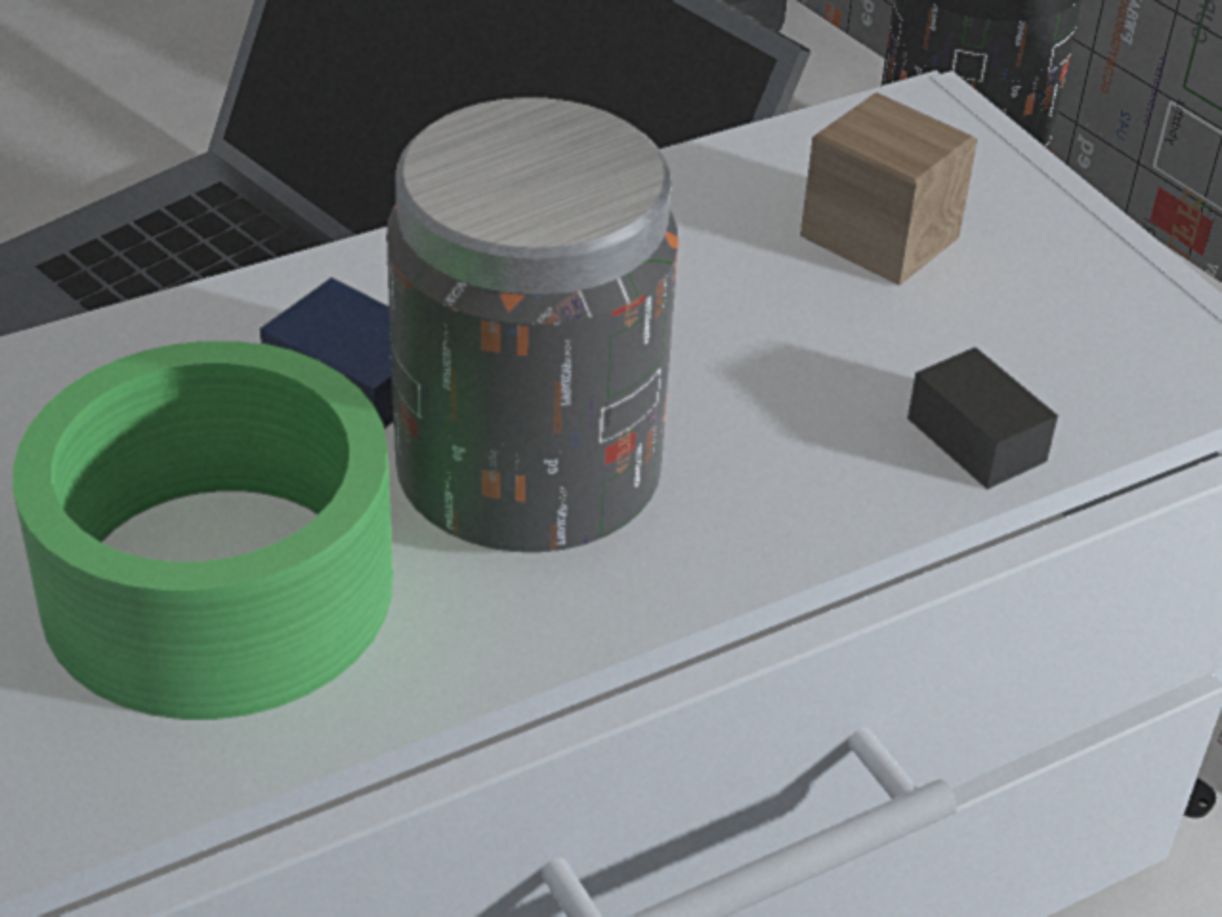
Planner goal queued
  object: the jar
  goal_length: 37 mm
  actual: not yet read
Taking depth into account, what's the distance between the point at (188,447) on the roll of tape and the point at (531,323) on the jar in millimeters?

Estimated: 121 millimetres.

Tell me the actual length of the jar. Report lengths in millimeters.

123 millimetres or so.

